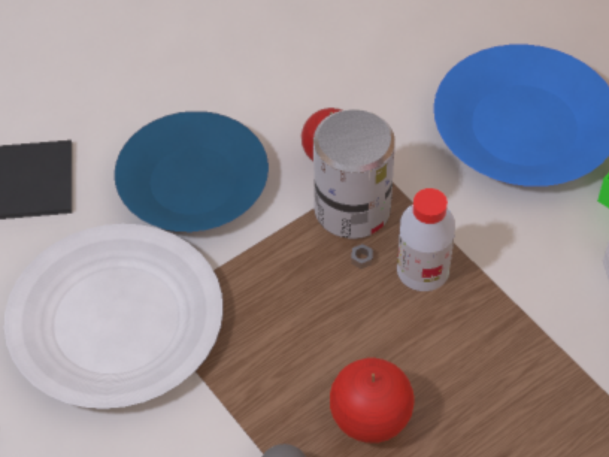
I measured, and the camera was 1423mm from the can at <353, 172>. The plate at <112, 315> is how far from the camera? 1466mm
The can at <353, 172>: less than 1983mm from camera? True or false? True
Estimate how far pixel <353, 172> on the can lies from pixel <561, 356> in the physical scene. 305mm
